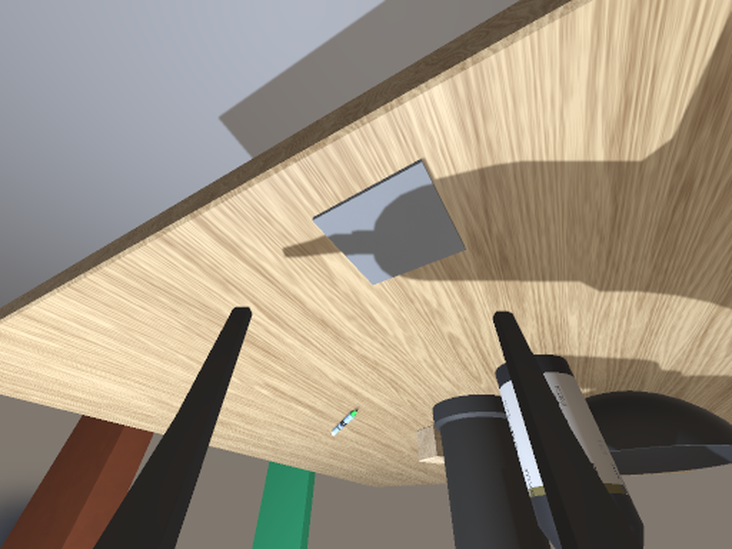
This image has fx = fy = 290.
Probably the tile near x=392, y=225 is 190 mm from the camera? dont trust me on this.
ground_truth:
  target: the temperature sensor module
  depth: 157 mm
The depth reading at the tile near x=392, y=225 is 133 mm.
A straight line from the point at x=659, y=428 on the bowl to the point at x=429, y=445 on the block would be 234 mm long.
